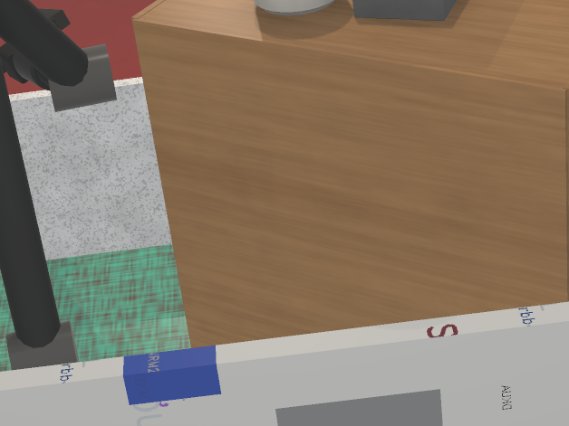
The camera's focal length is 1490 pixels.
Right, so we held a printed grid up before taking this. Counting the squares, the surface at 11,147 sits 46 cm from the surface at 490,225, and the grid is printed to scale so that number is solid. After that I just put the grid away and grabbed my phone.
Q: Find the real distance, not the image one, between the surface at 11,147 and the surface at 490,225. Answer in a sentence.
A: I'll go with the given 46 cm.
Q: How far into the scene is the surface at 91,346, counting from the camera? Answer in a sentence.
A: That's 160.7 cm.
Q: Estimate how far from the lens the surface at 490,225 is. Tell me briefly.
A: Depth: 108.5 cm.
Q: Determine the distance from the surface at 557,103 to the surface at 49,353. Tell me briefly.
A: Straight line: 58.5 cm.
